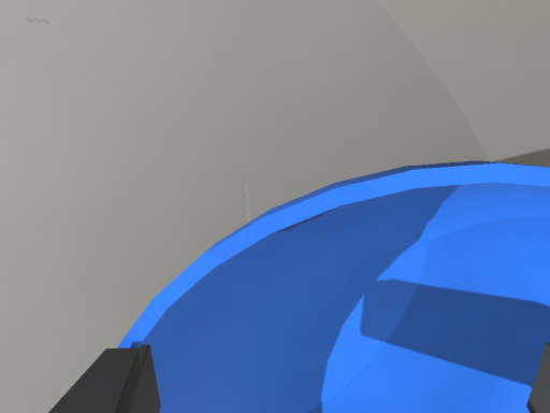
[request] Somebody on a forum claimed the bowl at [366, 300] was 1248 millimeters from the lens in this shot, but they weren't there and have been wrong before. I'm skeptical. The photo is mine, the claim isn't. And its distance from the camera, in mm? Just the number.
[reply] 124
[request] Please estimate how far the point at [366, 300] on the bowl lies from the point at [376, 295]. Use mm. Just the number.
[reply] 3
